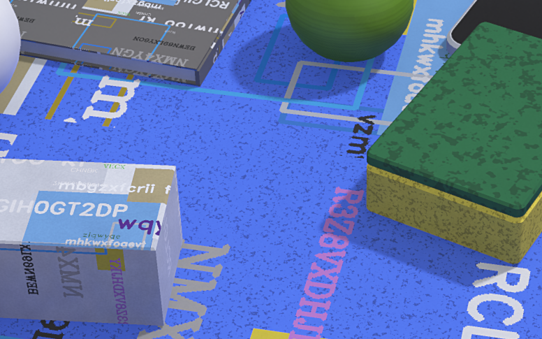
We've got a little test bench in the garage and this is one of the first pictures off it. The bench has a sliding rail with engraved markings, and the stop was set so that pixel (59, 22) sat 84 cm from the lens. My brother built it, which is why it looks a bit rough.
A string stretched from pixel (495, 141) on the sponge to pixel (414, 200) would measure 4.4 cm.
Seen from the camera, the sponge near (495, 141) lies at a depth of 71.6 cm.
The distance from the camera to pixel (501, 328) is 67.7 cm.
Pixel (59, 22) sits 84 cm from the camera.
